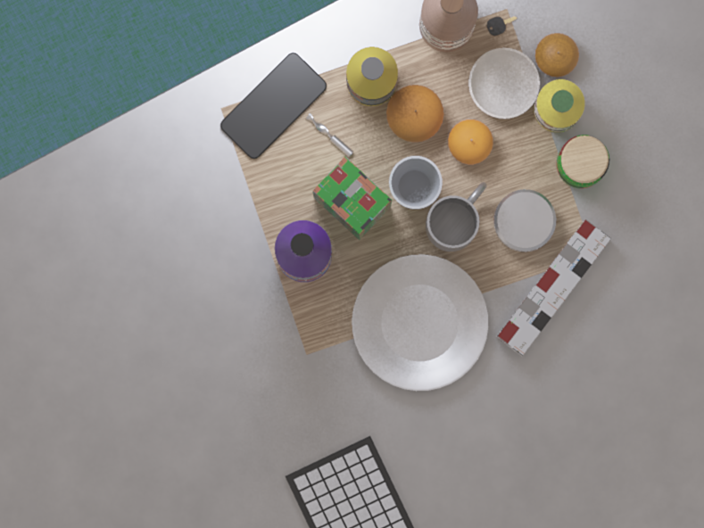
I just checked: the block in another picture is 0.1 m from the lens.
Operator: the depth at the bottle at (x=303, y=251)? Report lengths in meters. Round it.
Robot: The depth of the bottle at (x=303, y=251) is 5.2 m.
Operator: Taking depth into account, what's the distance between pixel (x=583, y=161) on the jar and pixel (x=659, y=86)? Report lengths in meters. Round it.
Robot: A string stretched from pixel (x=583, y=161) on the jar to pixel (x=659, y=86) would measure 0.2 m.
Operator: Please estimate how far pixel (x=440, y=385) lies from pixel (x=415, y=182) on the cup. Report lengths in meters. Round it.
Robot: The 3D distance between pixel (x=415, y=182) on the cup and pixel (x=440, y=385) comes to 0.3 m.
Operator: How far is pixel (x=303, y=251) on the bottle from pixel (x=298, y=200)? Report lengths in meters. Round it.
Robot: Measured point to point, pixel (x=303, y=251) on the bottle and pixel (x=298, y=200) are 0.3 m apart.
